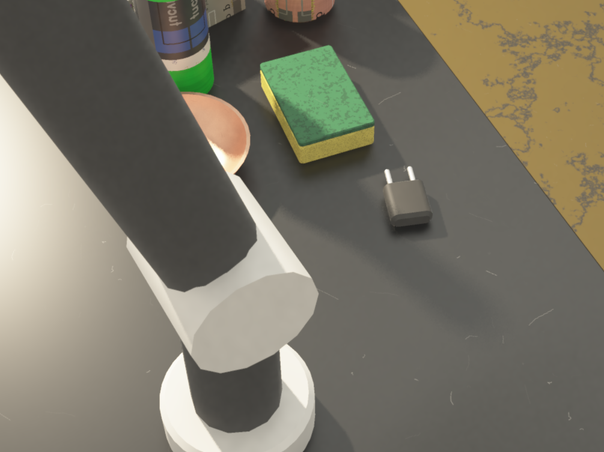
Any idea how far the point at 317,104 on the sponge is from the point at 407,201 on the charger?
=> Estimated: 0.122 meters.
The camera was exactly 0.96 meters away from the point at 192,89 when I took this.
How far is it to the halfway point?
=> It works out to 0.48 meters.
